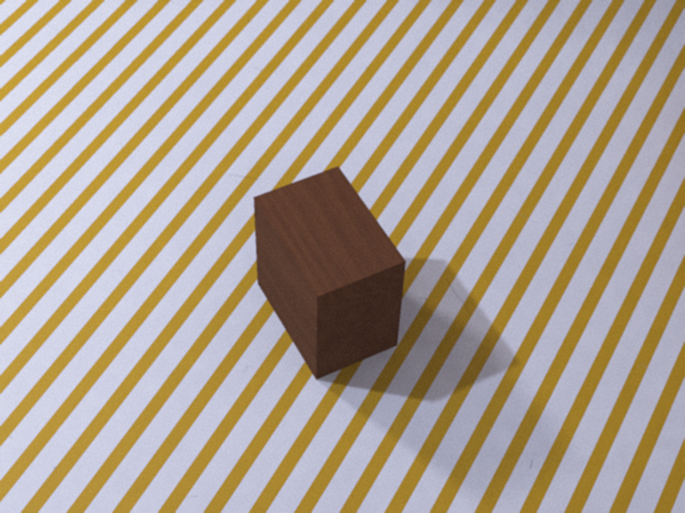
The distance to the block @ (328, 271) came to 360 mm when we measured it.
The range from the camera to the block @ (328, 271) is 360 mm.
